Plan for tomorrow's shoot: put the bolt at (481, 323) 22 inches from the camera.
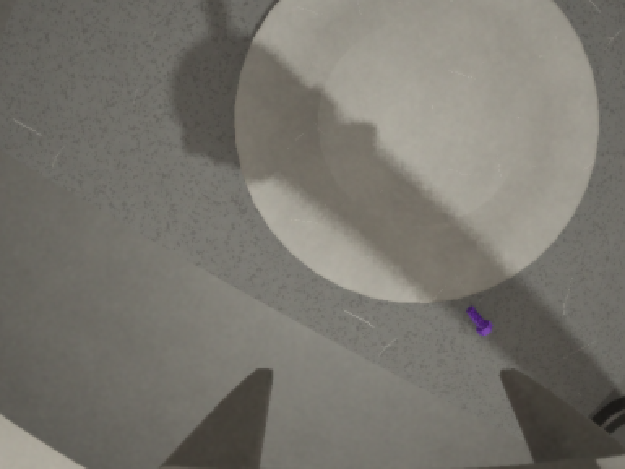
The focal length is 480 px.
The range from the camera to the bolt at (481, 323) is 15 inches.
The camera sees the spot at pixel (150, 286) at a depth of 15 inches.
